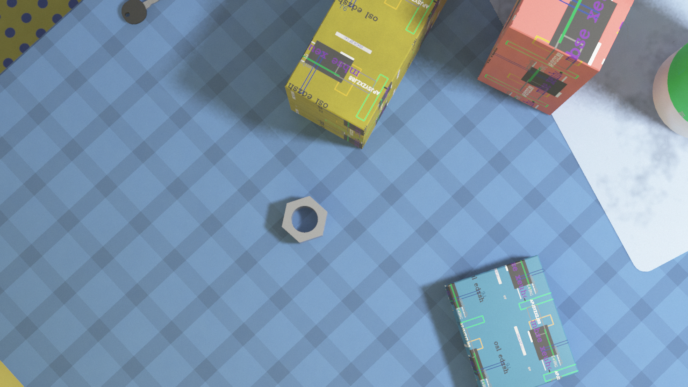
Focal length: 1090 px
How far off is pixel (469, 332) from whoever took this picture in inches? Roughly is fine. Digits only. 32
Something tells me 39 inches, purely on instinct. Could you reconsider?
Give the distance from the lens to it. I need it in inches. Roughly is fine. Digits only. 32
